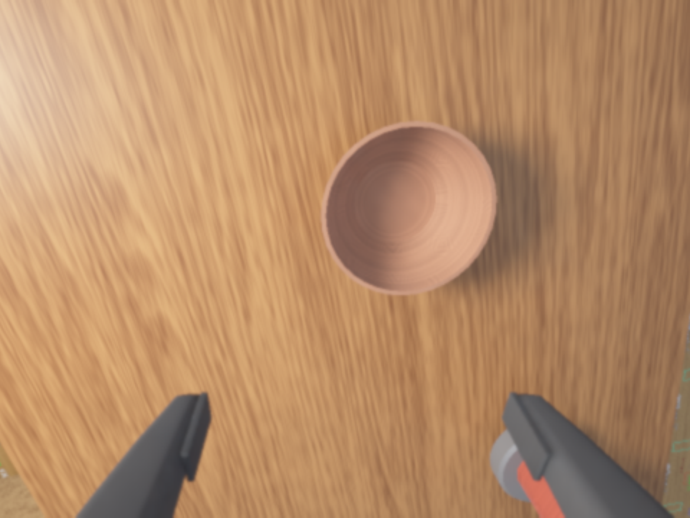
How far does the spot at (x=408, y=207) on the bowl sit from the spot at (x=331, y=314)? about 107 millimetres
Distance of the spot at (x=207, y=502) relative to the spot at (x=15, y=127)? about 367 millimetres
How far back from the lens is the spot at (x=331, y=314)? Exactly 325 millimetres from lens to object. 325 millimetres
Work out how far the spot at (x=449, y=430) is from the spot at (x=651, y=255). about 230 millimetres
